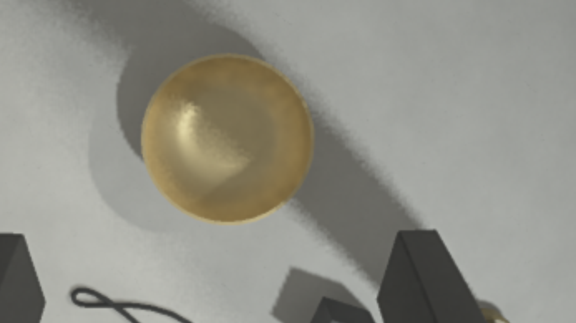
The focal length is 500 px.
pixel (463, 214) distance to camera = 45.8 cm.
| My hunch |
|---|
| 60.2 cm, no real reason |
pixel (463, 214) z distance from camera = 45.8 cm.
